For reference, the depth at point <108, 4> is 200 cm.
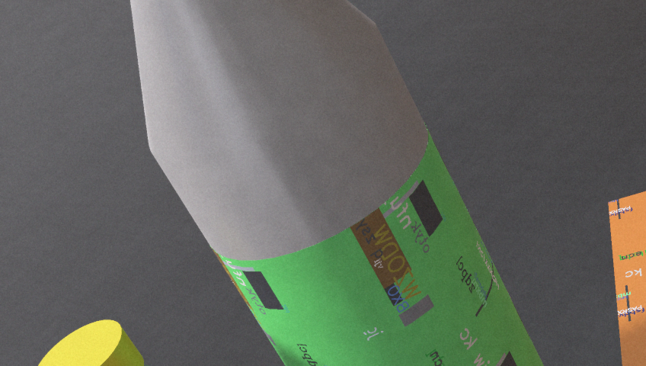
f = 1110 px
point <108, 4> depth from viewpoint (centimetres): 200
